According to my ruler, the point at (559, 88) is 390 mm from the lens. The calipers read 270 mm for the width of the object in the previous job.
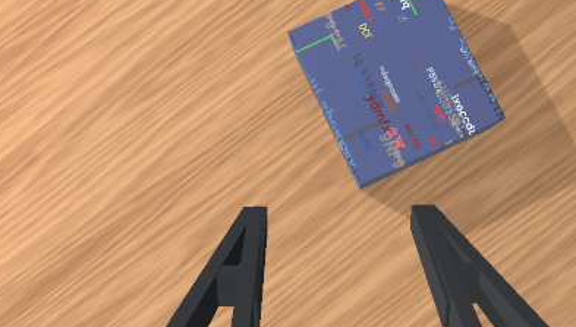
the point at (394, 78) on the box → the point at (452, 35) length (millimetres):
42
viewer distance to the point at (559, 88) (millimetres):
390
